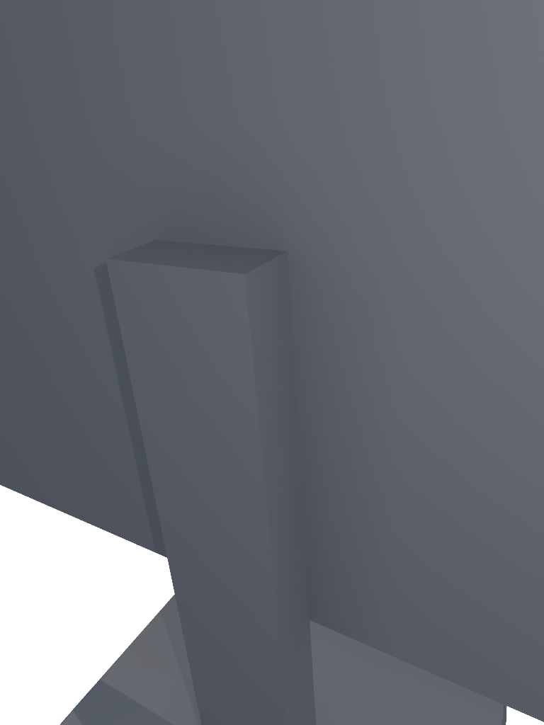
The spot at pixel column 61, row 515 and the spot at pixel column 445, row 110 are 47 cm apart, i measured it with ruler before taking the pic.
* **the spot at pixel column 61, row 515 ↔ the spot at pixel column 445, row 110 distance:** 47 cm.
